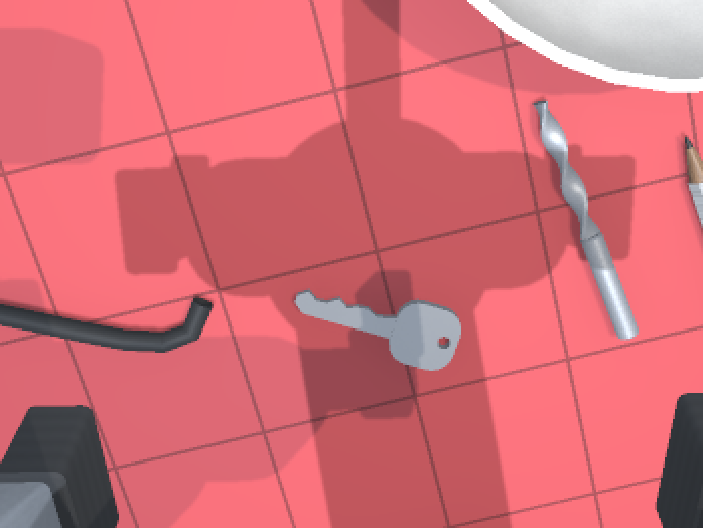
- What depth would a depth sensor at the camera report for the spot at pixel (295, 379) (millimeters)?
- 268 mm from the camera.
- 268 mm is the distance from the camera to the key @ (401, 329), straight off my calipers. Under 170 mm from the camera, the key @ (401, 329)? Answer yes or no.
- no
